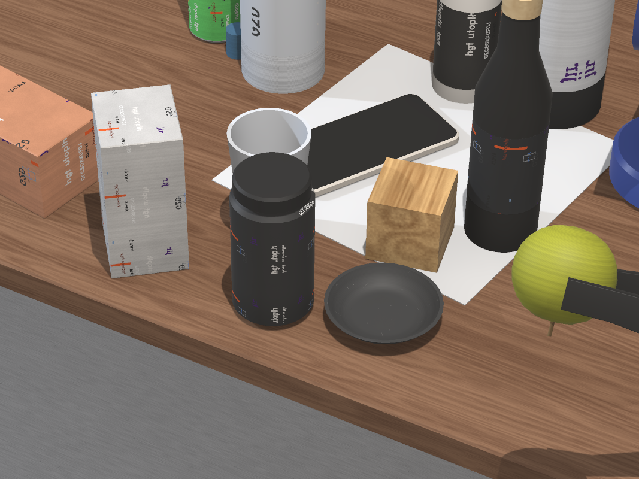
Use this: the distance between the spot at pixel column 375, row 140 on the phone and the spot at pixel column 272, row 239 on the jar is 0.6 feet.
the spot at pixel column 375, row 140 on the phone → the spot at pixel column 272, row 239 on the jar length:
0.6 feet
